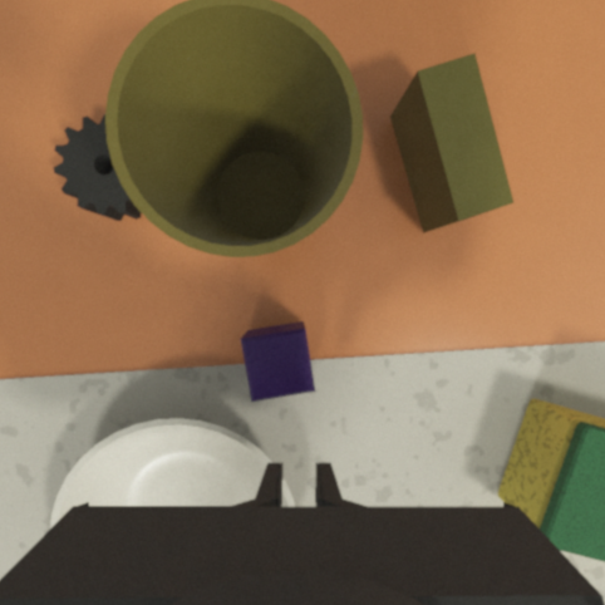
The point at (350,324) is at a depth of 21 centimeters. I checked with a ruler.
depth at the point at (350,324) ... 21 centimeters
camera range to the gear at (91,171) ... 18 centimeters
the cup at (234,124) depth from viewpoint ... 17 centimeters
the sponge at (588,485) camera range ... 17 centimeters
